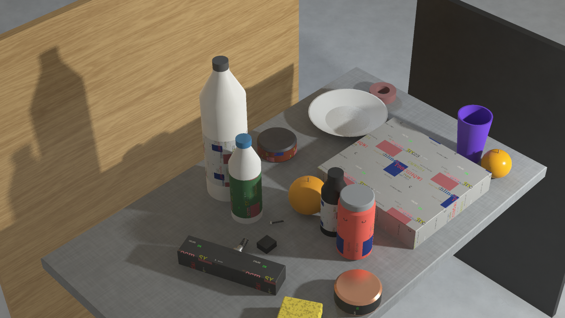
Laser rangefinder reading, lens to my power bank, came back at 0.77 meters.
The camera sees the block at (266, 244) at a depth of 1.7 meters.
